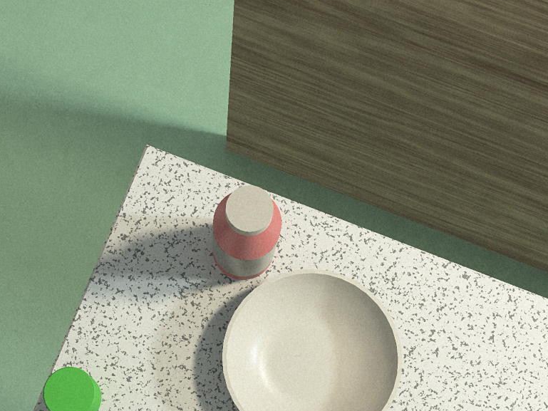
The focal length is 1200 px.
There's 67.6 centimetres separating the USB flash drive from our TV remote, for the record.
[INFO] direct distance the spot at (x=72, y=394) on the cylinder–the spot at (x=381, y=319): 22.3 centimetres
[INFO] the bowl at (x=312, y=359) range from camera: 86.3 centimetres
